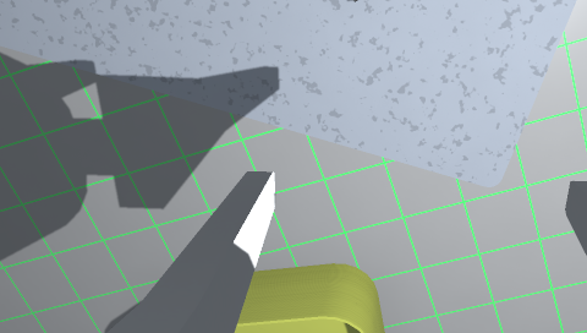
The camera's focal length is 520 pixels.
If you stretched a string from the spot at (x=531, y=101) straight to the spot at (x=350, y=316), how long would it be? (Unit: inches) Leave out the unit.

8.7

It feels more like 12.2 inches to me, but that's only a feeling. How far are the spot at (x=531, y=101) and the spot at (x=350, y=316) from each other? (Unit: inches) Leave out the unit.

8.7

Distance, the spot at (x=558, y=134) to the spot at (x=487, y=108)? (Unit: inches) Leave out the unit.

2.4

